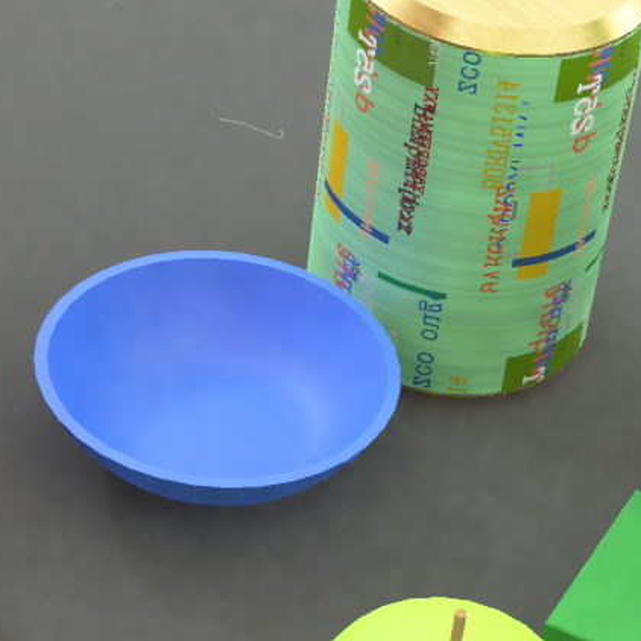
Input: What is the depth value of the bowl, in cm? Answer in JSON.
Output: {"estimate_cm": 65.5}
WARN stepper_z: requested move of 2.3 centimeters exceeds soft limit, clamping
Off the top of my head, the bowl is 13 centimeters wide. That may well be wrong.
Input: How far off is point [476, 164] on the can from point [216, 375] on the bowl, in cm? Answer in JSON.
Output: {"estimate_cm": 9}
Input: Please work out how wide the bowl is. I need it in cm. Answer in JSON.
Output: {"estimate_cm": 8.5}
